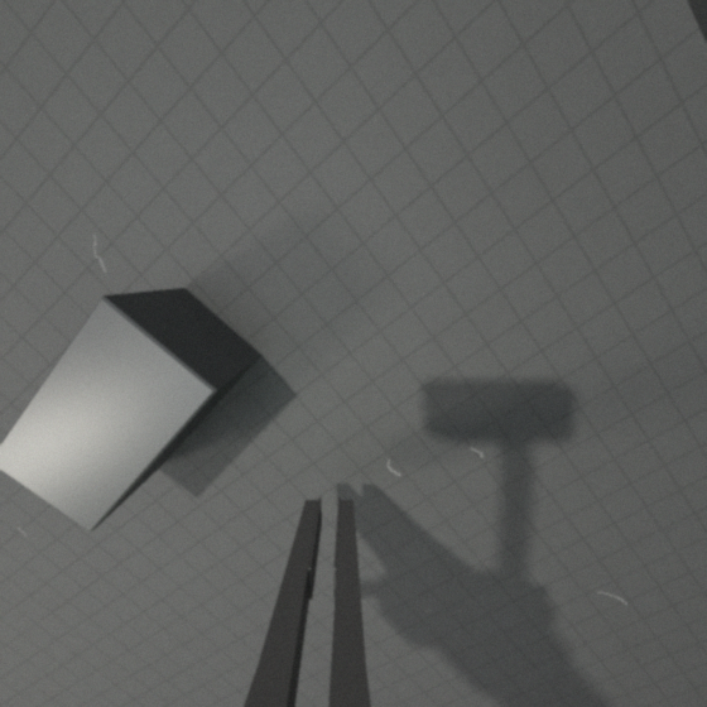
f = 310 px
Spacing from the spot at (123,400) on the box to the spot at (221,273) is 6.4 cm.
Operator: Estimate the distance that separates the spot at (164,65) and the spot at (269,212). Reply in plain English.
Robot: It comes to 6.4 cm.
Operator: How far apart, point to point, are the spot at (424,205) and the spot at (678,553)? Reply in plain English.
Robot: I get 22.2 cm.
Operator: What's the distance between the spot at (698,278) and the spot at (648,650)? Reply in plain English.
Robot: It comes to 21.5 cm.
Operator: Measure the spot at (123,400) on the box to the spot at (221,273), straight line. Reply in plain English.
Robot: I'll go with the given 6.4 cm.
